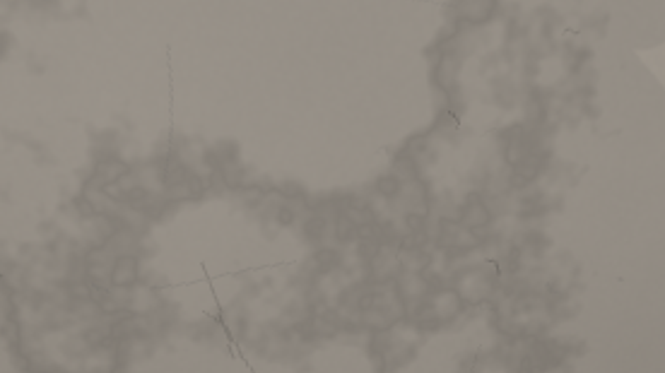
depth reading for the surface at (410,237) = 11 cm
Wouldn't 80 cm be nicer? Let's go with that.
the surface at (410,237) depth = 11 cm
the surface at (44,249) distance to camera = 10.5 cm
